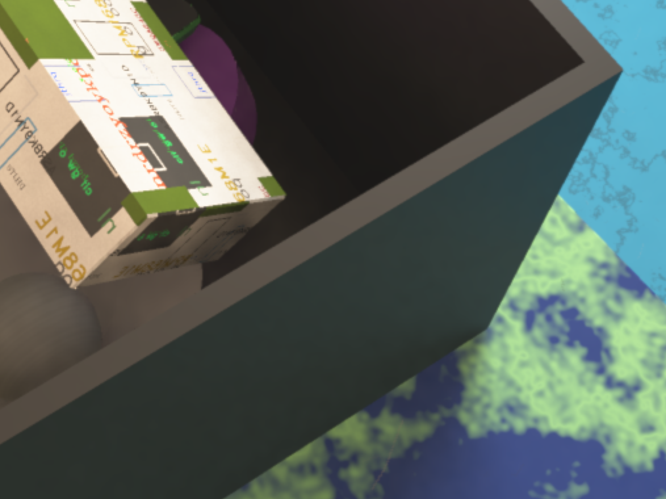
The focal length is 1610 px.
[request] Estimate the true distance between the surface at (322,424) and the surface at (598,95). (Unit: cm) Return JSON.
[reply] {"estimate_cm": 21.2}
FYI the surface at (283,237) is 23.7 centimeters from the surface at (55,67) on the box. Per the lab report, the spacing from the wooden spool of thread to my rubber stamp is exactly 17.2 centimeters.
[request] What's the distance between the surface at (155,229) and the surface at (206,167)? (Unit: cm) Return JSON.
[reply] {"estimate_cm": 4.3}
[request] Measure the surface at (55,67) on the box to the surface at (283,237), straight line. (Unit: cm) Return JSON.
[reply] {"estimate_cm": 23.7}
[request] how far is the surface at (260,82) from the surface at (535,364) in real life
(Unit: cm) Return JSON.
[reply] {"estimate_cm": 18.9}
